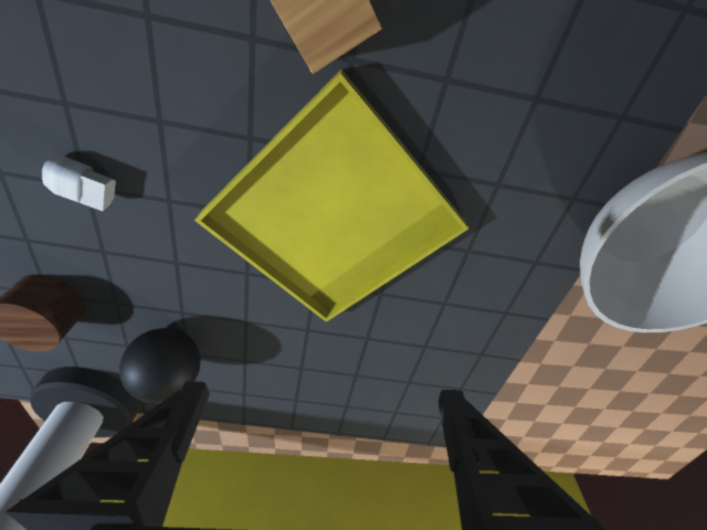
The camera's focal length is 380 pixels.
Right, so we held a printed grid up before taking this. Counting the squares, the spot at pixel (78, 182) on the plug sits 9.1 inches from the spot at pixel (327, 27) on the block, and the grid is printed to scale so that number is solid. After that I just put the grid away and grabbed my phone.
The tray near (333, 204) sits 12.8 inches from the camera.
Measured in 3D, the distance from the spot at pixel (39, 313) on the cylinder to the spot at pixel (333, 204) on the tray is 11.7 inches.
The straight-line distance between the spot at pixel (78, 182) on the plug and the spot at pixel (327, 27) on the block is 9.1 inches.
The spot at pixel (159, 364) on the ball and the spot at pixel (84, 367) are 7.1 inches apart.
